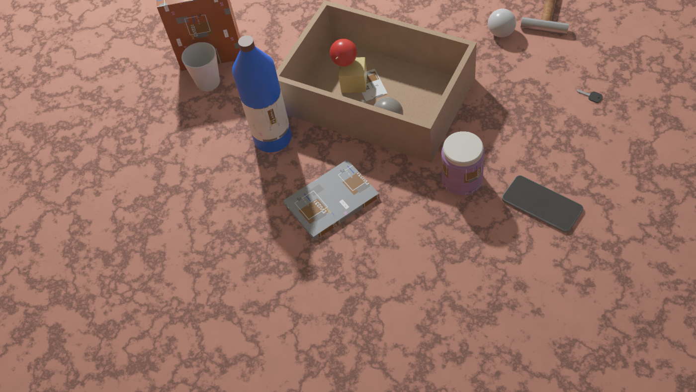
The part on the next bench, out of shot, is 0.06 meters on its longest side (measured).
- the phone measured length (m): 0.16
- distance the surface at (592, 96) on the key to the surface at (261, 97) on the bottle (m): 0.74
